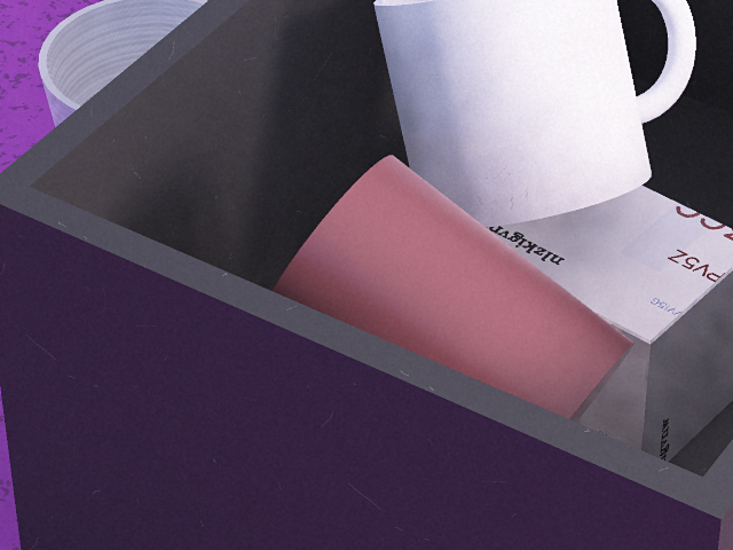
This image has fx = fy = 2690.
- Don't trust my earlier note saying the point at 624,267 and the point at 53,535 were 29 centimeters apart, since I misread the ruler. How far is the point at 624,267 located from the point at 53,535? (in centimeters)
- 22.2 centimetres
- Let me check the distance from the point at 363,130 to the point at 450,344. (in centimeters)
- 21.3 centimetres
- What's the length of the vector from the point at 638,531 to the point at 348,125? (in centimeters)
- 30.4 centimetres
